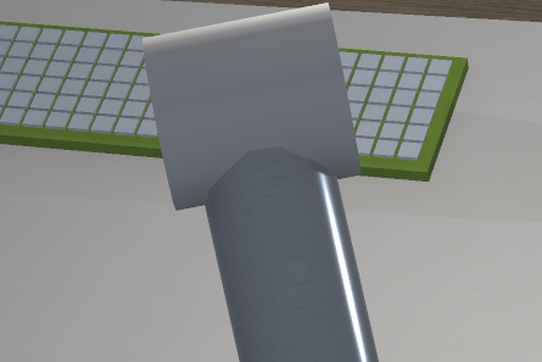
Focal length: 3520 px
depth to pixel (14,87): 279 cm
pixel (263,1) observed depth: 404 cm
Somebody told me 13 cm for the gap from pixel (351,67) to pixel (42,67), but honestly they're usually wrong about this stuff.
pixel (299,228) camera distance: 182 cm
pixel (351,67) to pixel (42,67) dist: 25 cm
